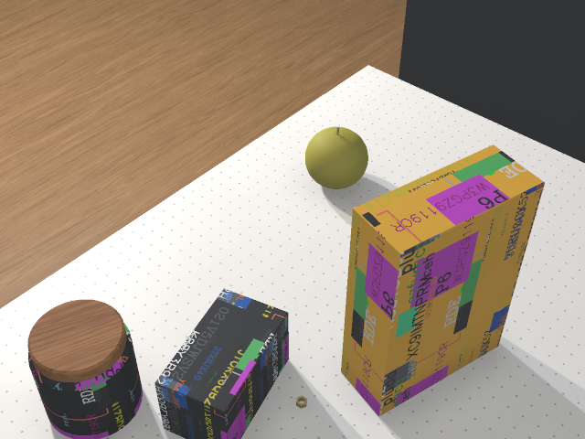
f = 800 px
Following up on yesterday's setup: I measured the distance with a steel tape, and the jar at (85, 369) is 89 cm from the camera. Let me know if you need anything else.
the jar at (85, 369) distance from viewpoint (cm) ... 89
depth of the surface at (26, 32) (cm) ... 344
